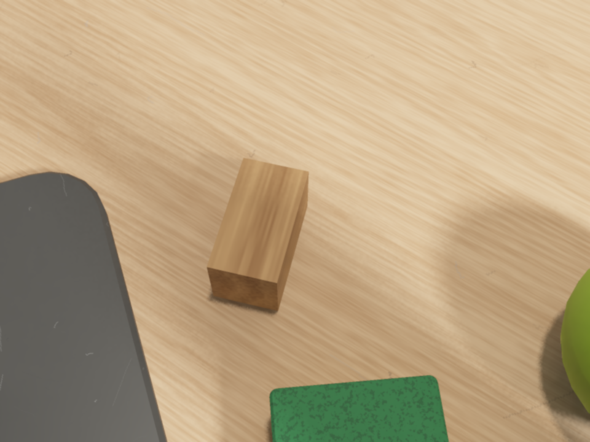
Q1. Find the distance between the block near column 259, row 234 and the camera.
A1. roughly 280 millimeters

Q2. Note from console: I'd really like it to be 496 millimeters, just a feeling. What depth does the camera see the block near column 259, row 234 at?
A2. roughly 280 millimeters

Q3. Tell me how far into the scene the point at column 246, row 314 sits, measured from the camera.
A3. roughly 293 millimeters

